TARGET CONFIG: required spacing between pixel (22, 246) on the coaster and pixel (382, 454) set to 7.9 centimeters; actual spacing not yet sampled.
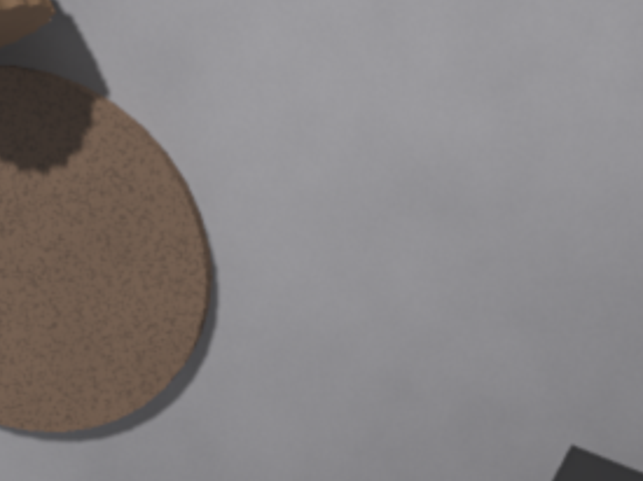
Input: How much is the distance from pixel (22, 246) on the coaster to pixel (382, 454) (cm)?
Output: around 9.5 centimeters
